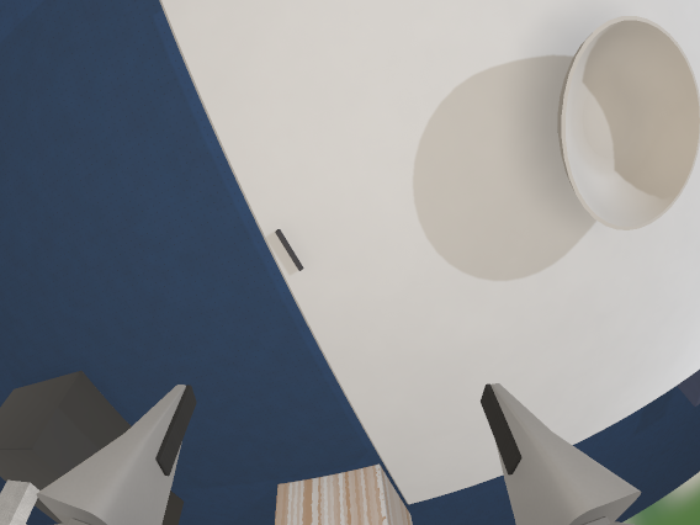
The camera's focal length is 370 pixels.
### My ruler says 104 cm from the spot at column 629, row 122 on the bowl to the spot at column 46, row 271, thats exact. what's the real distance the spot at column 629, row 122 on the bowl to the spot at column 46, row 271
104 cm

